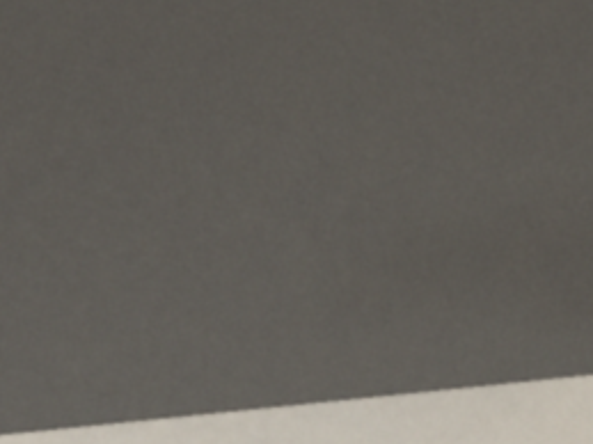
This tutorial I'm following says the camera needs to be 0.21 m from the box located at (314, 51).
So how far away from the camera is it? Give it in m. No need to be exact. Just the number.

0.18

